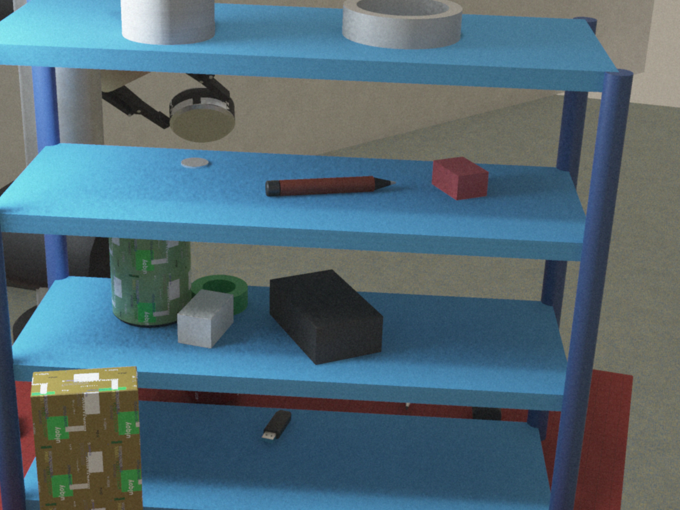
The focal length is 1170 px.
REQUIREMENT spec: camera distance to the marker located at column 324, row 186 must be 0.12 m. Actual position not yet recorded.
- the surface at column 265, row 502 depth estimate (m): 1.07
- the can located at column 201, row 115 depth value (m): 1.501
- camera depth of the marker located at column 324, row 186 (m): 1.006
